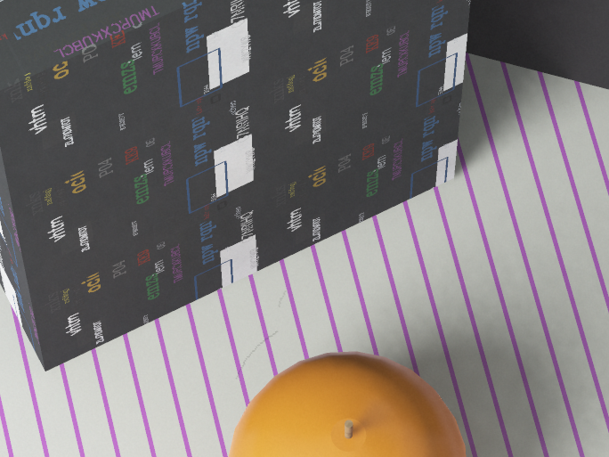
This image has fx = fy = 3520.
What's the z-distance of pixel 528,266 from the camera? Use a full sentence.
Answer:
Pixel 528,266 sits 117 centimeters from the camera.
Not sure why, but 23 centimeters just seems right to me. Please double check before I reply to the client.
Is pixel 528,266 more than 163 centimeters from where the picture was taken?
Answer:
No
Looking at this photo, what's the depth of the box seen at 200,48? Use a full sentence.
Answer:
The camera is separated from the box seen at 200,48 by 99 centimeters.
